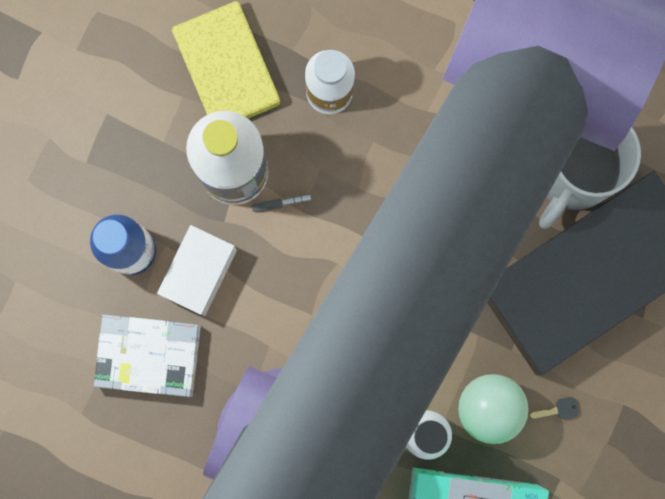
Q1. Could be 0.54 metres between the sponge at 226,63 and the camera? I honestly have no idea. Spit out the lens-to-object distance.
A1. 1.369 metres

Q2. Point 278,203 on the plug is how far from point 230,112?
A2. 0.156 metres

